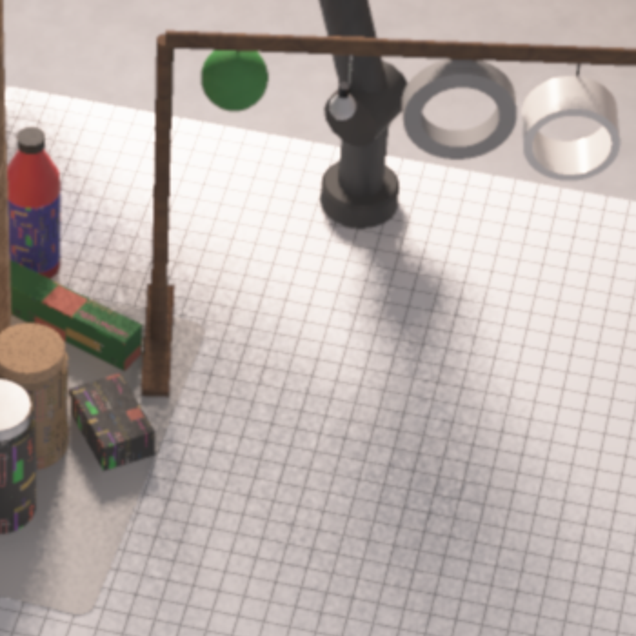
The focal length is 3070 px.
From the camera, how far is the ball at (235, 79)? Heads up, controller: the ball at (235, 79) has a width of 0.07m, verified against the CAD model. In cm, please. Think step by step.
Real size = 7.0 cm (given)
Edge pixels: (200, 81), (268, 81)
Size in pixels = 268 - 200 = 68 px
Depth = focal length * real size / size in pixels = 3070 * 7.0 / 68 = 316.0 cm
